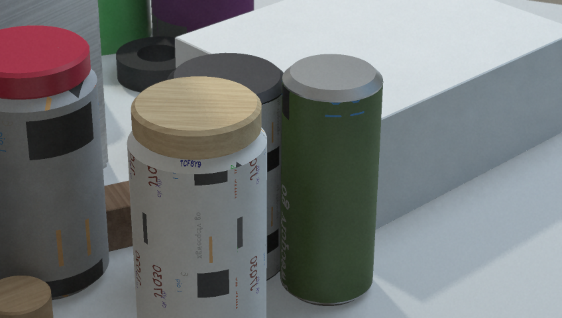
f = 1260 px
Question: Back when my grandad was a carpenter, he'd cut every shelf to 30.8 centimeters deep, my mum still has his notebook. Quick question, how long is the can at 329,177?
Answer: 14 centimeters

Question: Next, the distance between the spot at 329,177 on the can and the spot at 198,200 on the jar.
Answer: 10.2 centimeters

